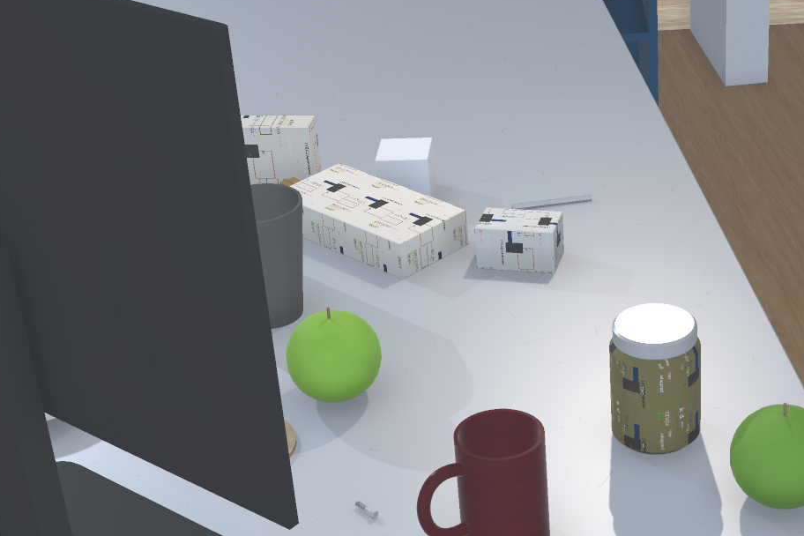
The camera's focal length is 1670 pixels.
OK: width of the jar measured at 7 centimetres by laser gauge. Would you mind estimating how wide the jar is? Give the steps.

Actual size ≈ 7.0 cm (from the question)
Answer: 7.0 cm
